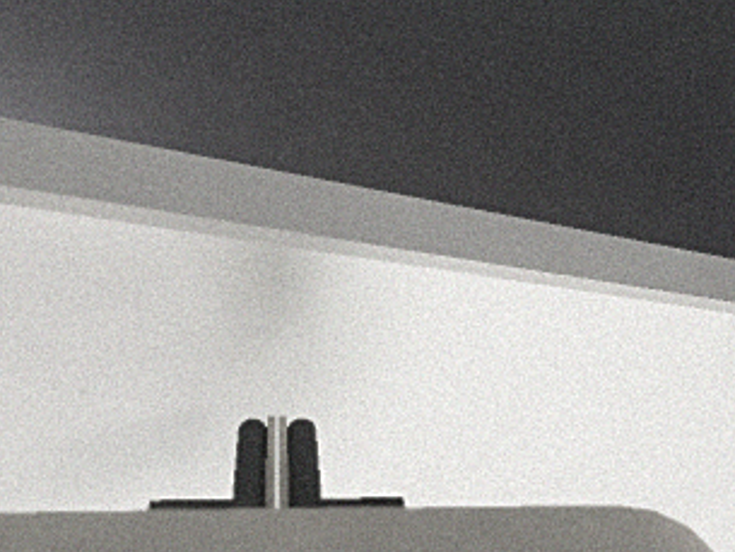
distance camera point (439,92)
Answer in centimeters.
Around 105.7 centimetres
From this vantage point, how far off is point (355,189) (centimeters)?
Around 18.8 centimetres
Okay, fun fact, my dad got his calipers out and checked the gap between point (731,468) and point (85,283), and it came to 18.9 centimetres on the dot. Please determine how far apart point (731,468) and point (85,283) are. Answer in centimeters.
18.9 centimetres
